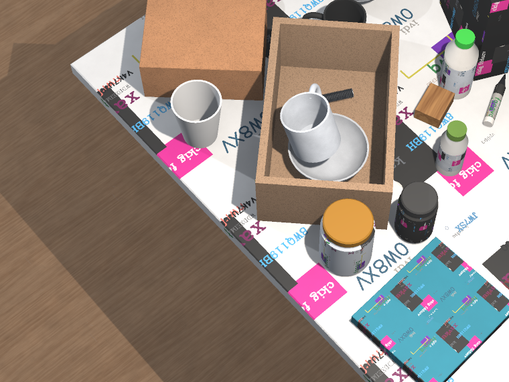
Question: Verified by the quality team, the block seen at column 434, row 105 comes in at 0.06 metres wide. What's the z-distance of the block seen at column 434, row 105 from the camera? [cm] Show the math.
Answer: Real size ≈ 6.0 cm (given)
Edge pixels: (422, 98), (446, 112)
Size in pixels = √((446 − 422)² + (112 − 98)²) = 28 px
Focal length ≈ 1180 px
Depth = focal length × real size / size in pixels = 1180 × 6.0 / 28 = 252.9 cm
